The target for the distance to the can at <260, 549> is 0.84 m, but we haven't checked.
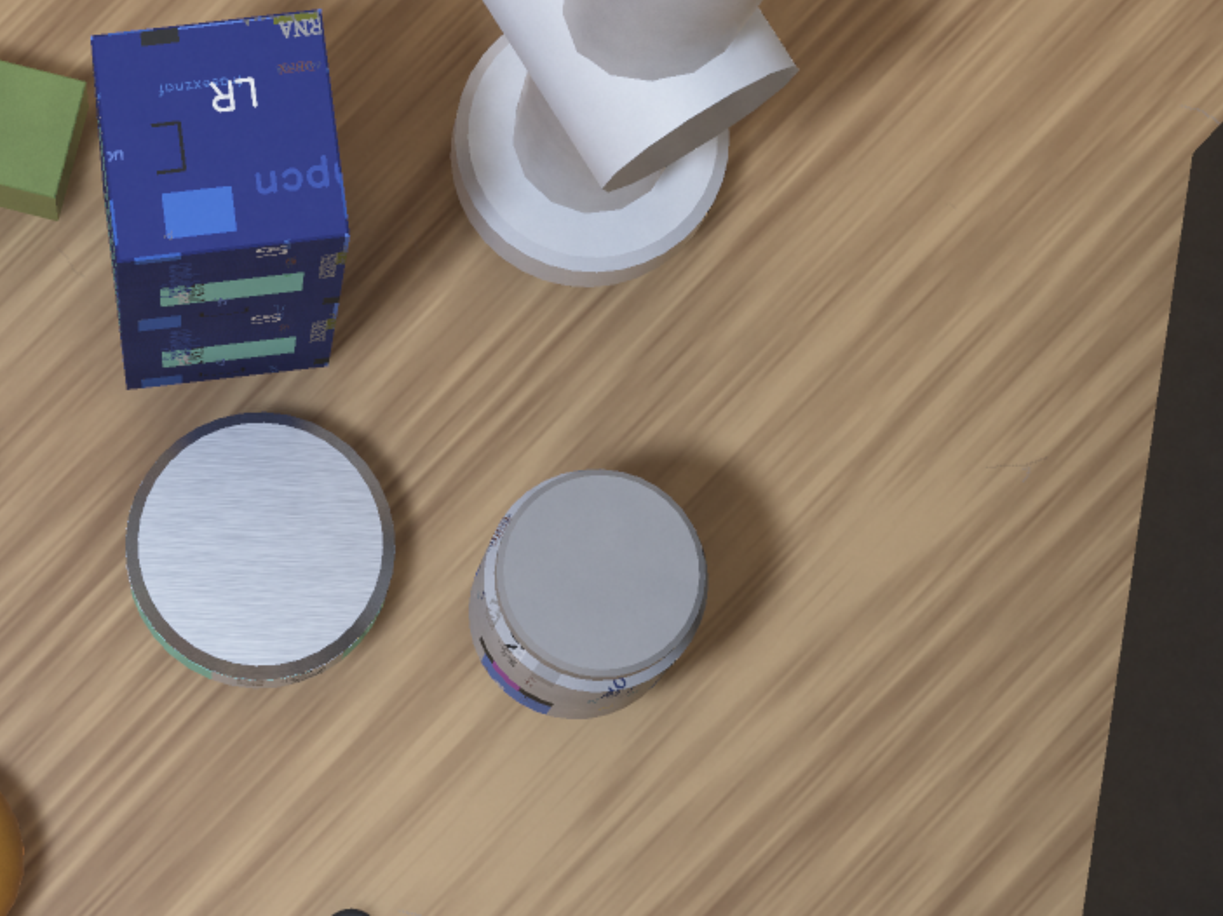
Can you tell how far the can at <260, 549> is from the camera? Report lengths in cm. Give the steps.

True size ≈ 8.4 cm
Endpoints: (126, 550), (394, 550)
Size in pixels = 394 − 126 = 268 px
Focal length ≈ 5130 px
Distance from the camera = focal length × true size / size in pixels = 5130 × 8.4 / 268 = 160.8 cm
